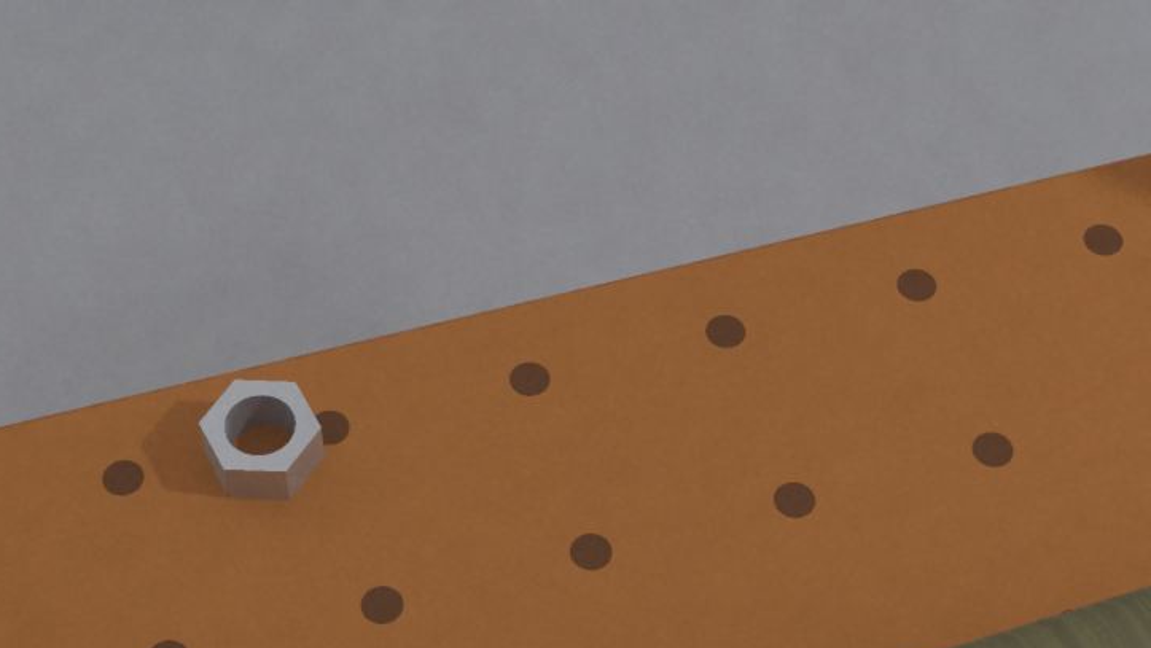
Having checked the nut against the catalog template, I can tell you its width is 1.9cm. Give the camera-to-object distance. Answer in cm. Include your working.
True size = 1.9 cm (your figure)
Opposite edges: (202, 440), (322, 440)
Size in pixels = 322 - 202 = 120 px
Focal length: about 2460 px
Distance from the camera = focal length * true size / size in pixels = 2460 * 1.9 / 120 = 39.0 cm
